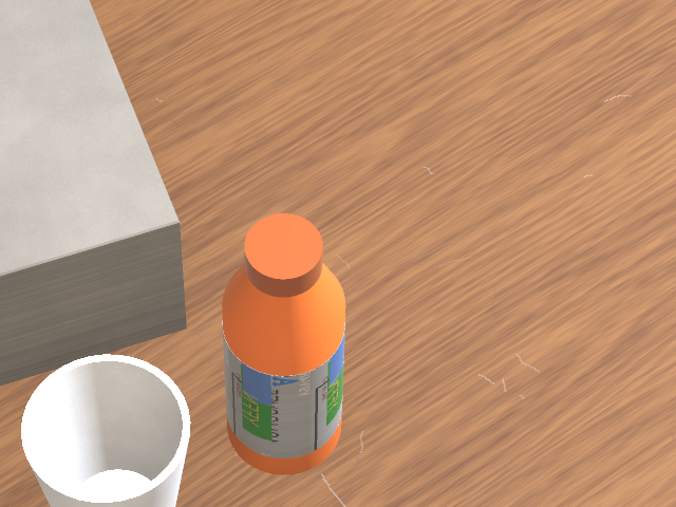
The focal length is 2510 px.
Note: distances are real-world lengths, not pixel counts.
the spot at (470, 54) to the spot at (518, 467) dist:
220 mm
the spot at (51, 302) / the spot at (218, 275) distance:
99 mm
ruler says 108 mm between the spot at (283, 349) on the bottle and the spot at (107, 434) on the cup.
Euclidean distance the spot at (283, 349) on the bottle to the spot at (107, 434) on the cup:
108 mm
